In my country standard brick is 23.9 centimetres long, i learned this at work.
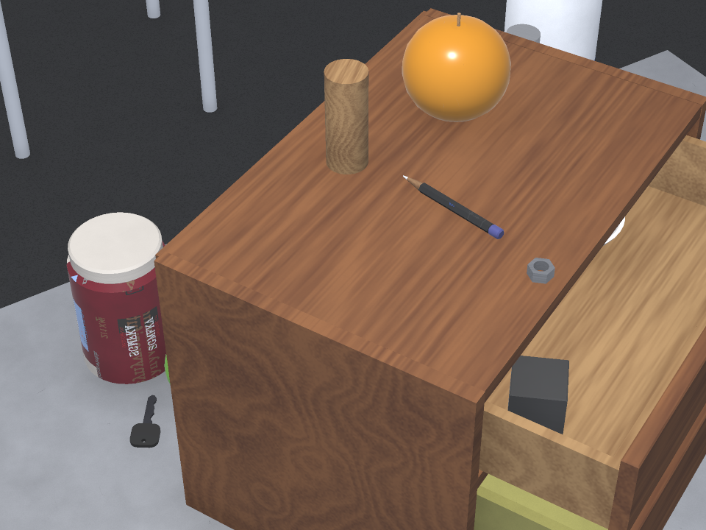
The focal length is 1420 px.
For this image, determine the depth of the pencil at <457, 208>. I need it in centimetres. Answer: The distance from the camera to the pencil at <457, 208> is 100.6 centimetres.
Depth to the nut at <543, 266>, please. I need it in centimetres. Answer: The range from the camera to the nut at <543, 266> is 96.5 centimetres.
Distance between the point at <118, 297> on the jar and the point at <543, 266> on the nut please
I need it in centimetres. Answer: Taking depth into account, the point at <118, 297> on the jar and the point at <543, 266> on the nut are 38.7 centimetres apart.
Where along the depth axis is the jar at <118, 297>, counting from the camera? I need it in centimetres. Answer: The jar at <118, 297> sits 117.5 centimetres from the camera.
